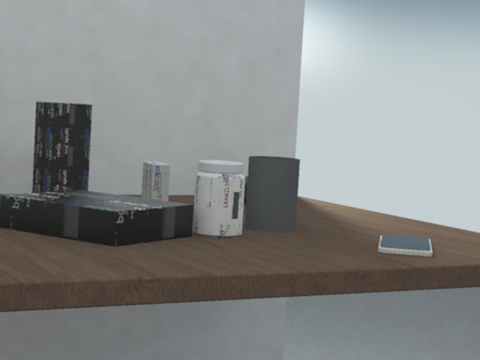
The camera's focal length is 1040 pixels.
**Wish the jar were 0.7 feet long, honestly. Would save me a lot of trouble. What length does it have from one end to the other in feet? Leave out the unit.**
0.4

